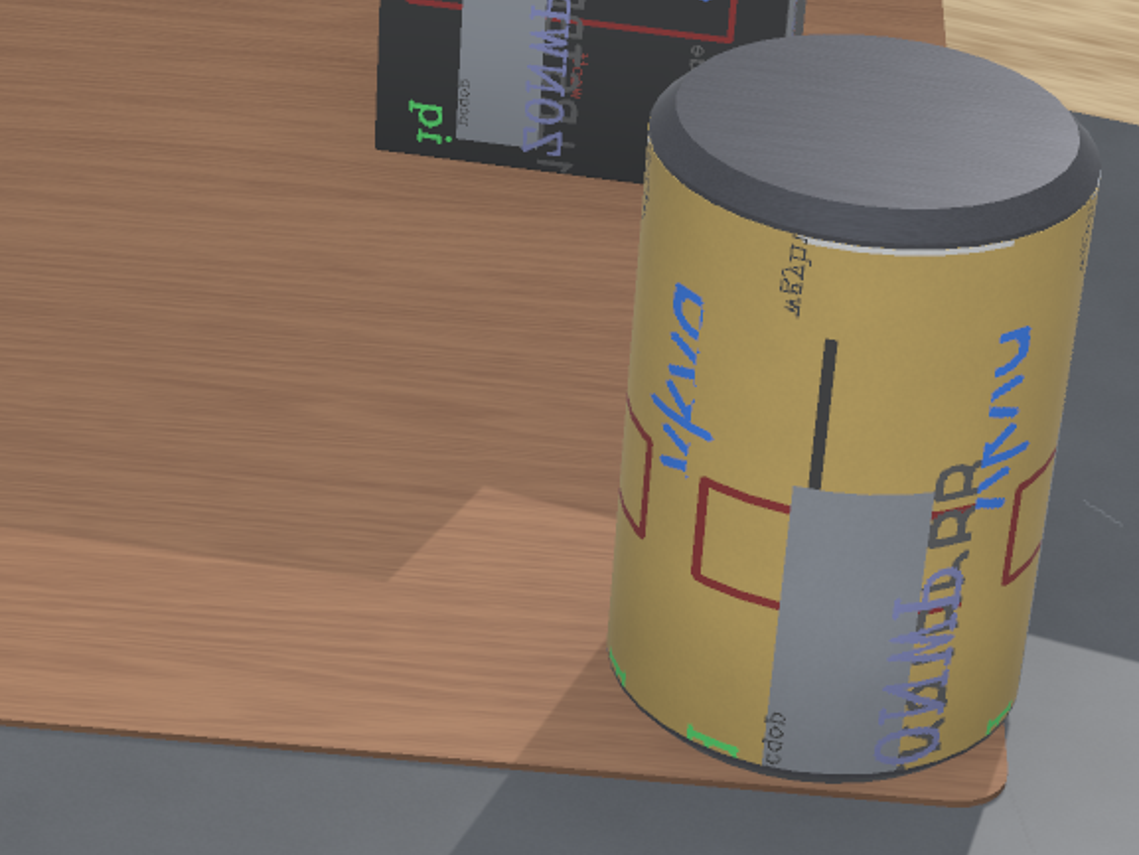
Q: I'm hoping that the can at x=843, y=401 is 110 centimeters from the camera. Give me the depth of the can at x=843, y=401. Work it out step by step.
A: Actual size ≈ 7.2 cm
Edges: (628, 391), (1059, 427)
Size in the image = sqrt((1059 - 628)^2 + (427 - 391)^2) = 433 px
Focal length ≈ 3340 px
Distance from the camera = focal length * actual size / size in the image = 3340 * 7.2 / 433 = 55.5 cm
